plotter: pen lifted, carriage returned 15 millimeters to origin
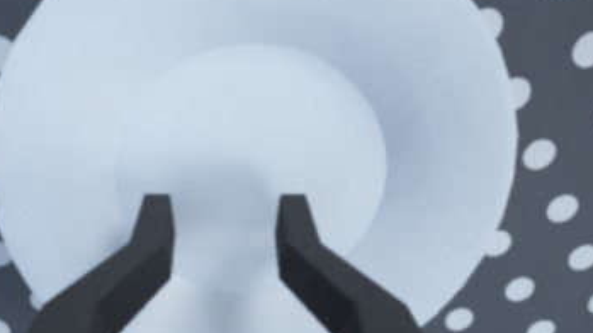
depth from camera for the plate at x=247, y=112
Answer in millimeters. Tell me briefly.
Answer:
It's roughly 129 millimeters from the lens.
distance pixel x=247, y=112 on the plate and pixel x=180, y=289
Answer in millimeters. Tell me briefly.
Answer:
About 65 millimeters.
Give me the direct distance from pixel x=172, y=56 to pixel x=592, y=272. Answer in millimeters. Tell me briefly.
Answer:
Estimated: 168 millimeters.
